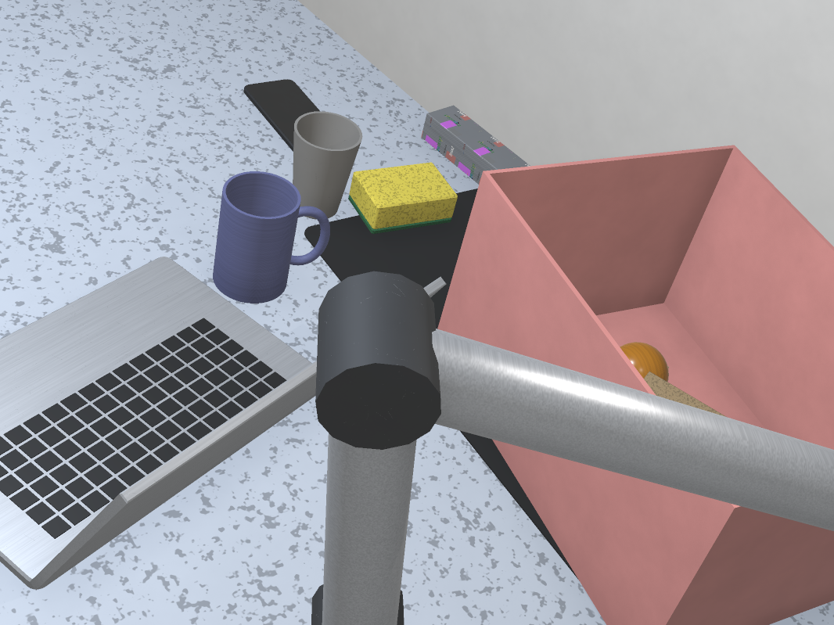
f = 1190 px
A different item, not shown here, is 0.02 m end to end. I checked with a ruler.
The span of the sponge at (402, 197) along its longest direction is 0.116 m.
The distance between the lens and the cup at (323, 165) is 1.266 m.
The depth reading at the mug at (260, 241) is 1.147 m.
